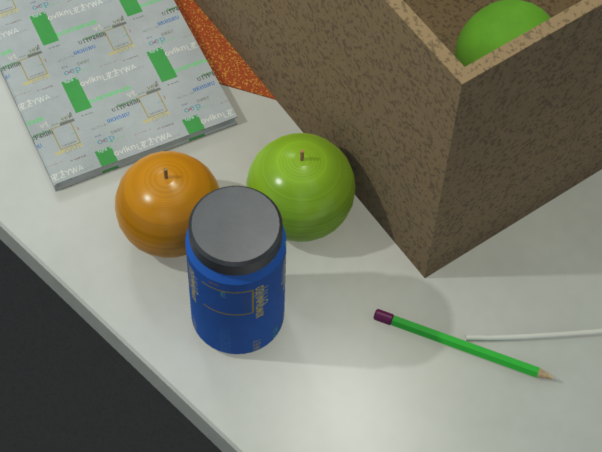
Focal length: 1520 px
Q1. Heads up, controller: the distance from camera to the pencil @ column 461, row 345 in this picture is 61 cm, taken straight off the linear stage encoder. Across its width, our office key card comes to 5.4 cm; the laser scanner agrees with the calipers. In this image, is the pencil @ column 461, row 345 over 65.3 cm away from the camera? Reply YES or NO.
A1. NO.

